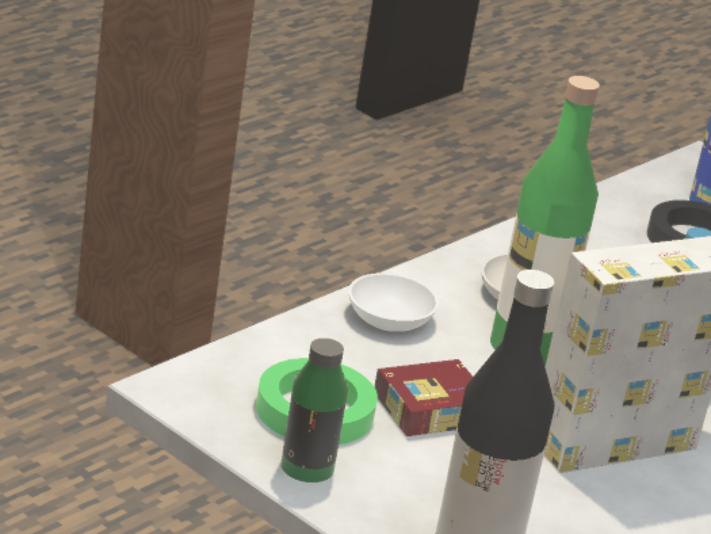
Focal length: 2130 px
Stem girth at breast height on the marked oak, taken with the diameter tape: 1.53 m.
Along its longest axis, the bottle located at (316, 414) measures 0.14 m.
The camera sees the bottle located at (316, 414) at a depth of 1.9 m.
